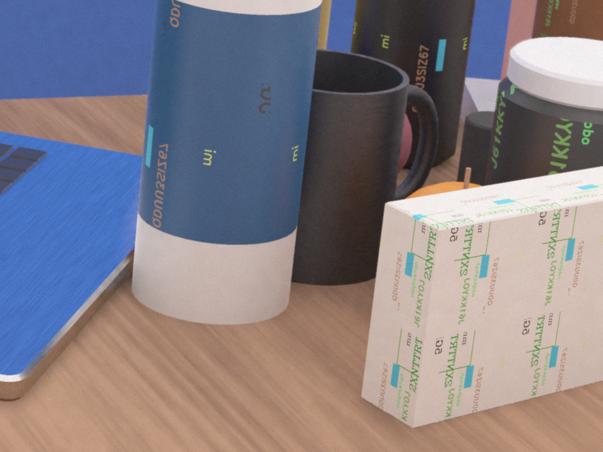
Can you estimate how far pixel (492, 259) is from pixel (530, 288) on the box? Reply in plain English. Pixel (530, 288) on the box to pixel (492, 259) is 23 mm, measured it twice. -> I get 23 mm.
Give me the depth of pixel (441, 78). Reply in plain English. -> Depth: 957 mm.
